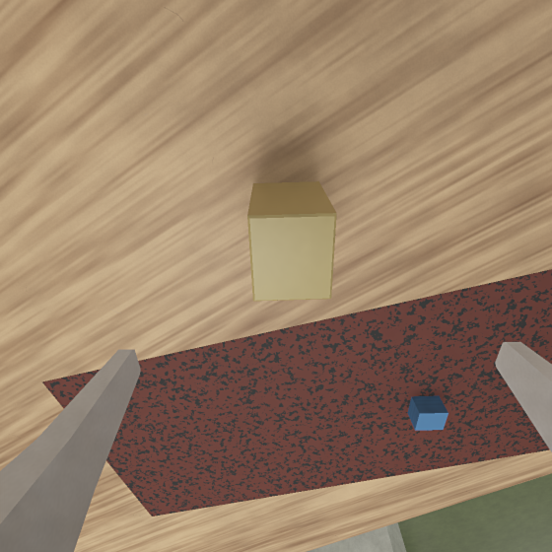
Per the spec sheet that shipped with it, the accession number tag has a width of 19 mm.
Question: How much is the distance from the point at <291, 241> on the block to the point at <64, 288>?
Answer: They're about 174 mm apart.

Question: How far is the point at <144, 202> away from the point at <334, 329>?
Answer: It comes to 157 mm.

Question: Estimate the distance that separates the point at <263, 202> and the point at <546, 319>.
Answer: That's roughly 235 mm.

